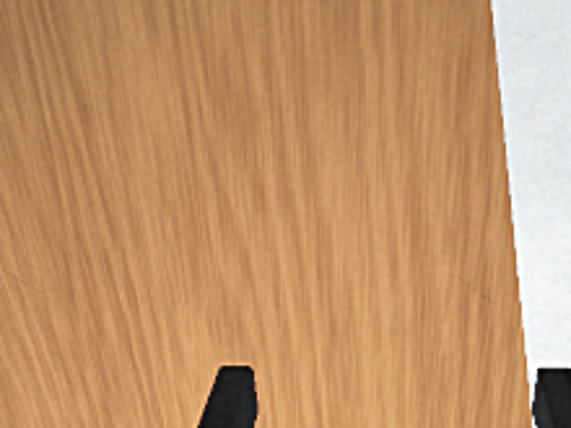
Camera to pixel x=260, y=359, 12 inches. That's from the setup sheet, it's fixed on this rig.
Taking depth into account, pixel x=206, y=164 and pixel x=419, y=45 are 3.8 inches apart.
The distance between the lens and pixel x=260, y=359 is 12 inches.
